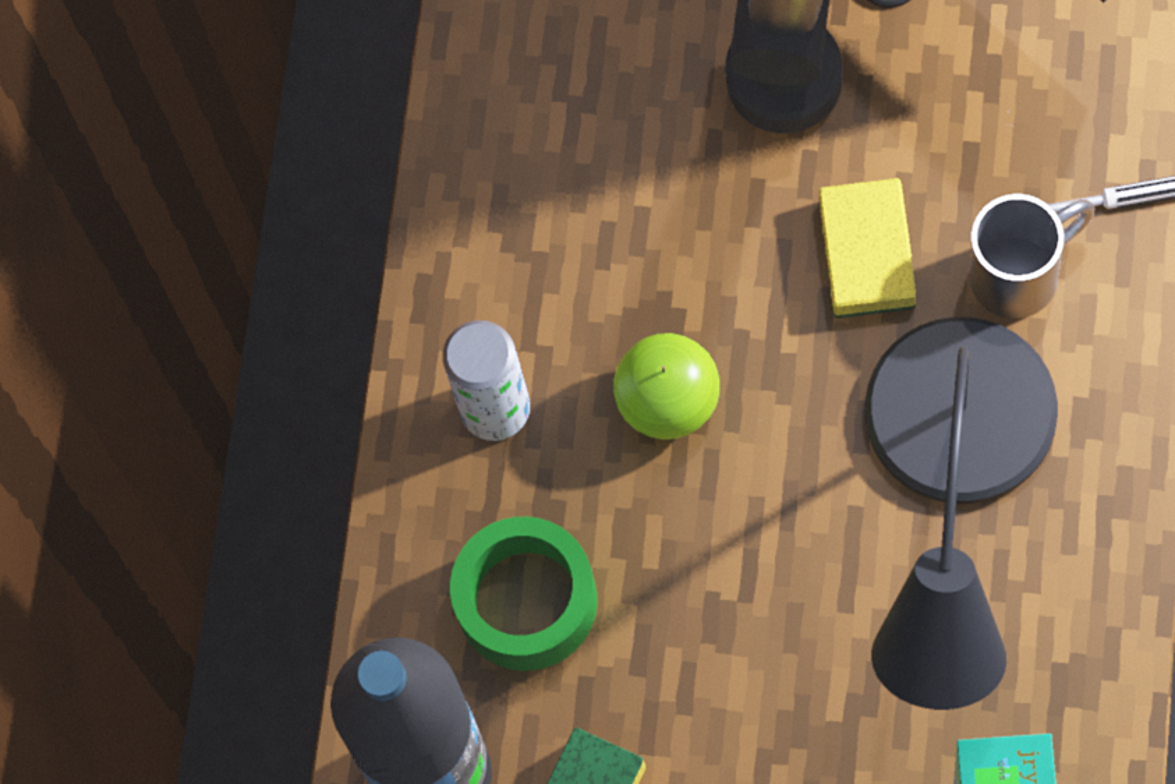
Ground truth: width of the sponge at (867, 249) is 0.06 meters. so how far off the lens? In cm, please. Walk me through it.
True span ~ 6.0 cm (as stated)
Edge pixels: (827, 253), (907, 243)
Span in pixels = sqrt((907 - 827)**2 + (253 - 243)**2) = 81 px
Focal length ~ 3900 px
Distance from the camera = focal length * true span / span in pixels = 3900 * 6.0 / 81 = 288.9 cm
